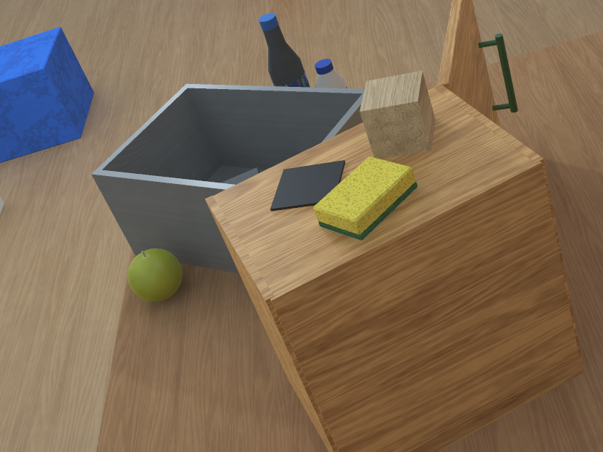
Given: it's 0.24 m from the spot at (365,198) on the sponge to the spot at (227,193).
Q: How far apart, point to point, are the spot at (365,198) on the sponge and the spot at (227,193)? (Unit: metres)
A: 0.24 m
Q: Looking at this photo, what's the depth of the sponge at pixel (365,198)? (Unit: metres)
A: About 1.089 m
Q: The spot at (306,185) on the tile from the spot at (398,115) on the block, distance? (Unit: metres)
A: About 0.149 m
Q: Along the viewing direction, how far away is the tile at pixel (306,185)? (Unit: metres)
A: About 1.2 m
